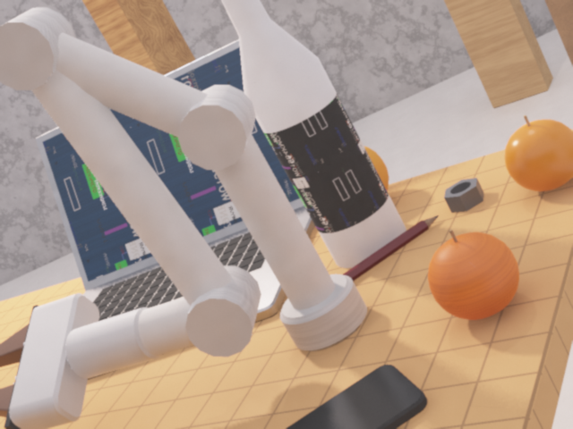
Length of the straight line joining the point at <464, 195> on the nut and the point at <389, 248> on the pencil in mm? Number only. 85
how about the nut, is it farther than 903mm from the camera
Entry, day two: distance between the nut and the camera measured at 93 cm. Yes
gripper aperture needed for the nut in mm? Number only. 37
